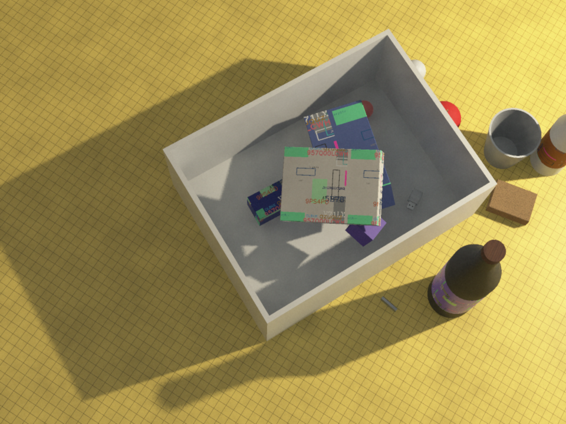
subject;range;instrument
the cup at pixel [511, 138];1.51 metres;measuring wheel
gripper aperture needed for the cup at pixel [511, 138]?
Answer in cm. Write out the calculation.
Depth = 151.0 cm (your figure)
Opposite edges: (484, 152), (536, 119)
Size in the image = √((536 − 484)² + (152 − 119)²) = 62 px
Focal length ≈ 910 px
True size = depth × size in the image ÷ focal length = 151.0 × 62 ÷ 910 = 10.3 cm
